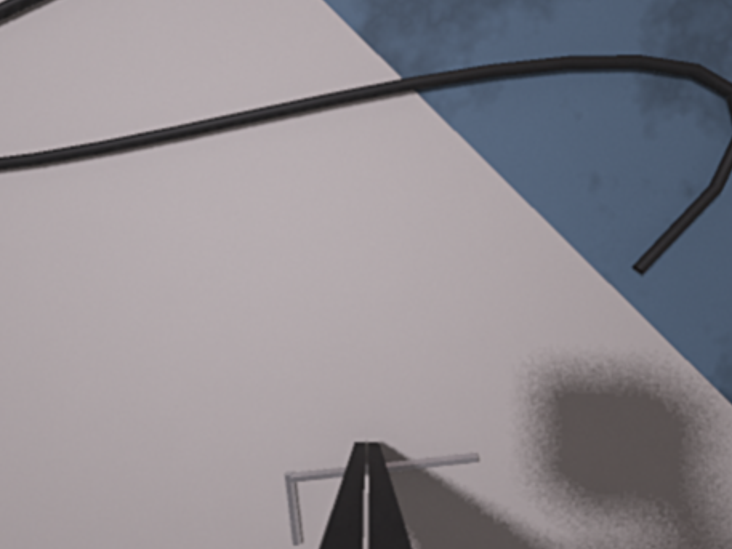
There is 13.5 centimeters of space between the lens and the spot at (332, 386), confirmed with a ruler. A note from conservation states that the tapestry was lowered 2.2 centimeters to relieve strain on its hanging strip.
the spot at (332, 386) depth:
13.5 centimeters
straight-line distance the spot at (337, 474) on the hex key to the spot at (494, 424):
5 centimeters
